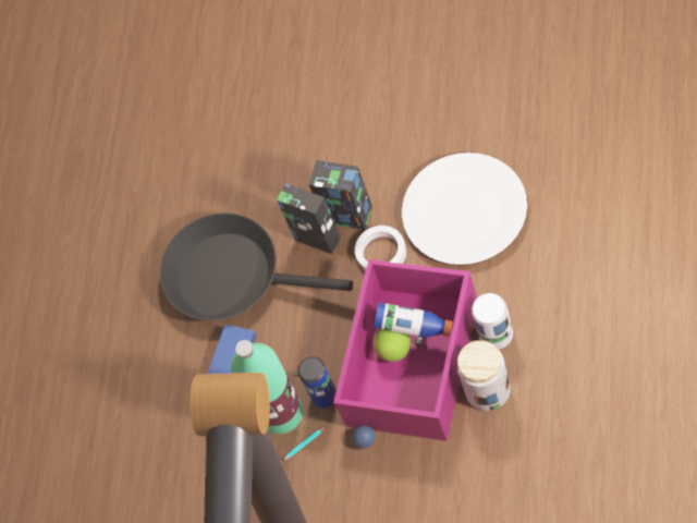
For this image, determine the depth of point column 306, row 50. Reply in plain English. Its depth is about 3.97 m.
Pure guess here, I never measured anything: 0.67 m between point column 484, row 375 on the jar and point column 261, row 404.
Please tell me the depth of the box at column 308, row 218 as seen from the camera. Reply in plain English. Maybe 3.62 m.
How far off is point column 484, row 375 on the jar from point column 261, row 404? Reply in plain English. The distance is about 0.68 m.
